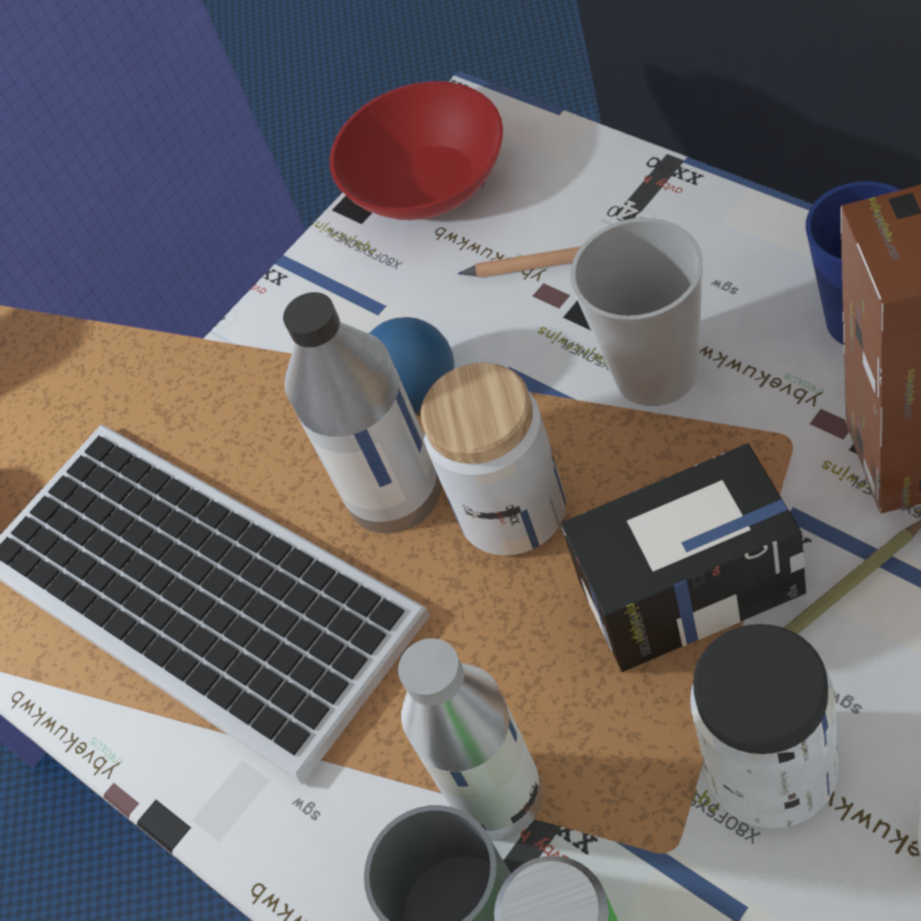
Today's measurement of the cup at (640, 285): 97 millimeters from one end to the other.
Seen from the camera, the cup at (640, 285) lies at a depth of 775 millimeters.
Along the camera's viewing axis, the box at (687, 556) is 661 millimeters out.
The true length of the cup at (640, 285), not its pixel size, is 97 millimeters.
